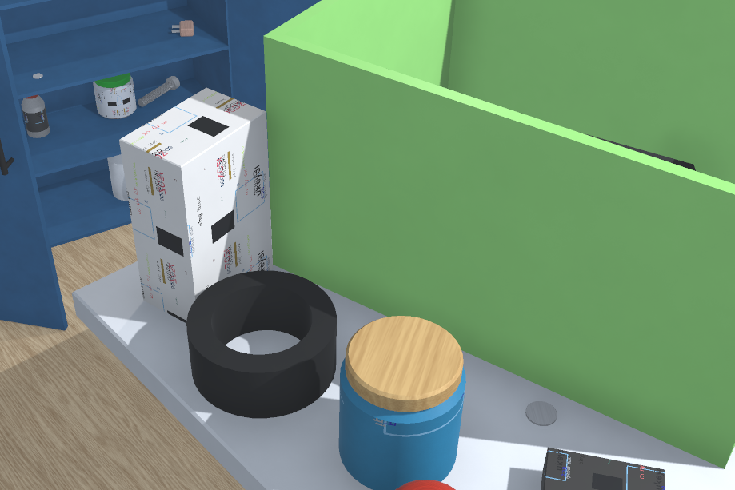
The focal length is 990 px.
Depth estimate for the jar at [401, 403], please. 24.5 inches
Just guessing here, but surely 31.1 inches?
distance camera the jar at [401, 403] 24.5 inches
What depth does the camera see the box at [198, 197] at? 28.9 inches
